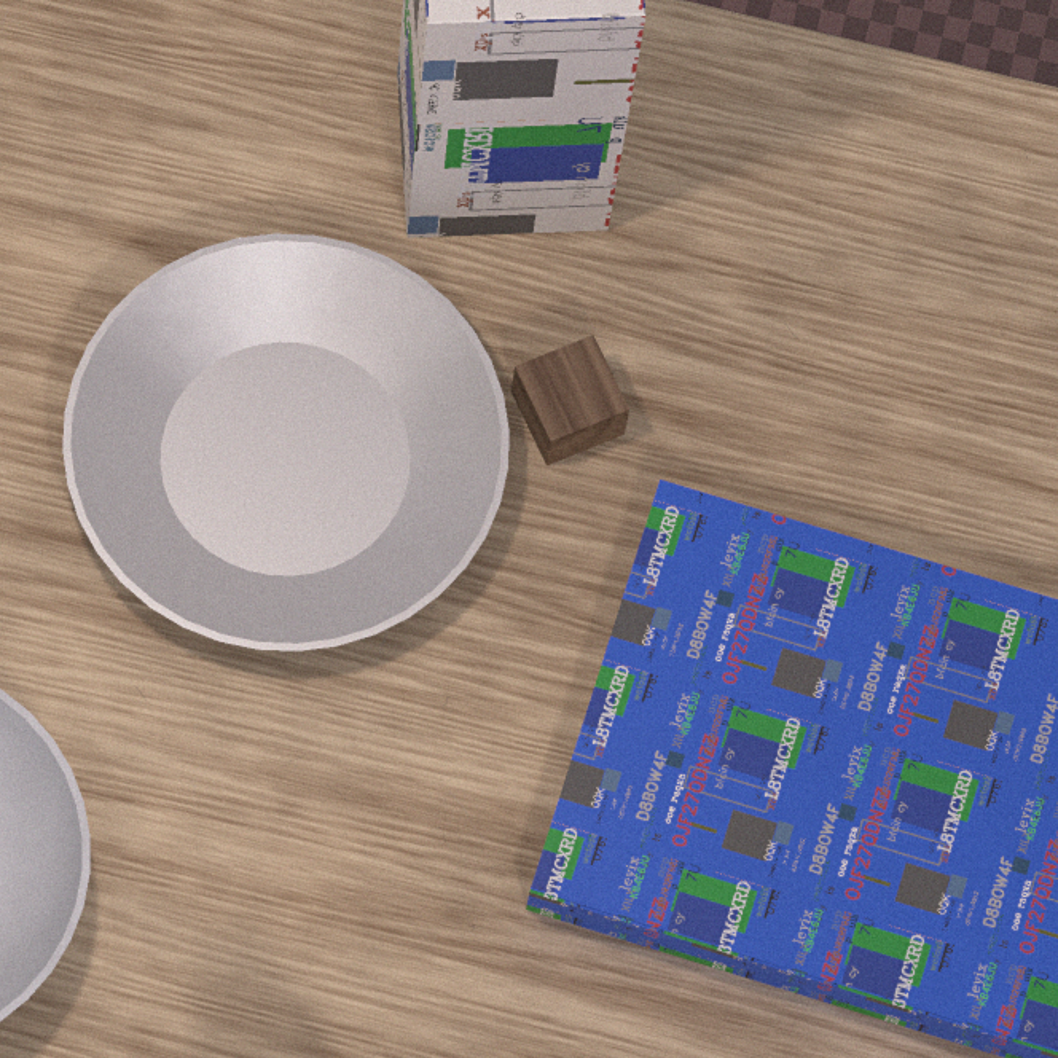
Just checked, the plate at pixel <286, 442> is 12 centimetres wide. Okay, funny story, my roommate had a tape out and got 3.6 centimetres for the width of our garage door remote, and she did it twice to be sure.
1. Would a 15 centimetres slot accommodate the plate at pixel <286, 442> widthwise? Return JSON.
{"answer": true}
